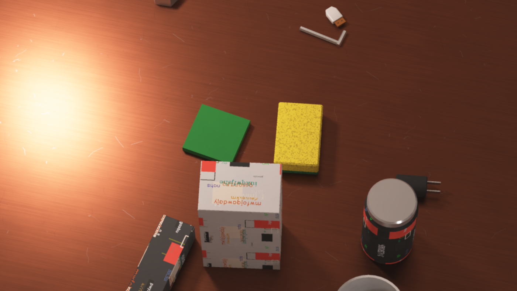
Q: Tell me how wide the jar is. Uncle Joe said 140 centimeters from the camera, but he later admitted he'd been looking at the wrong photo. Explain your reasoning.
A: Distance from the camera ≈ 224.1 cm
Endpoints: (363, 217), (415, 224)
Apparent span = √((415 - 363)² + (224 - 217)²) = 52 px
Focal length ≈ 1810 px
Real span = distance from the camera × apparent span / focal length = 224.1 × 52 / 1810 = 6.4 cm
